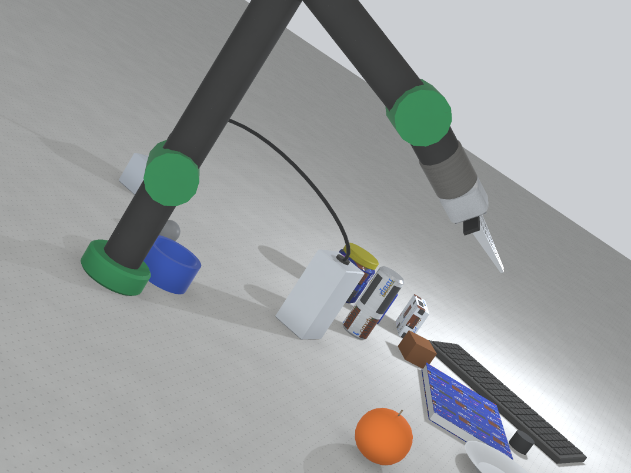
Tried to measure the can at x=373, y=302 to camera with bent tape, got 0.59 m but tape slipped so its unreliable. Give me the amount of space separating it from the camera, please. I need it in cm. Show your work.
Physical size ~ 5.1 cm
Edge pixels: (361, 295), (384, 311)
Apparent size = sqrt((384 - 361)**2 + (311 - 295)**2) = 28 px
Focal length ~ 1080 px
Depth = focal length * physical size / apparent size = 1080 * 5.1 / 28 = 196.7 cm
